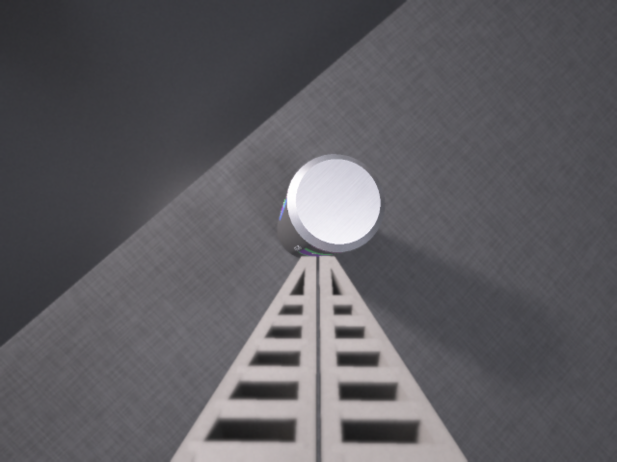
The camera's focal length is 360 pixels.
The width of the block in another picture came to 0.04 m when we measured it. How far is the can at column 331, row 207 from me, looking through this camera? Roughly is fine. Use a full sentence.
Along the camera's viewing axis, the can at column 331, row 207 is 0.18 m out.

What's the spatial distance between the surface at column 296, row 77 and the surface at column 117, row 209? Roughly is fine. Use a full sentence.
Taking depth into account, the surface at column 296, row 77 and the surface at column 117, row 209 are 0.71 m apart.

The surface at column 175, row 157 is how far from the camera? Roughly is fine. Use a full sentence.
The surface at column 175, row 157 has a depth from the camera of 1.11 m.

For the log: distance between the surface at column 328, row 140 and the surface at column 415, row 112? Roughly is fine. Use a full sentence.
The straight-line distance between the surface at column 328, row 140 and the surface at column 415, row 112 is 0.09 m.

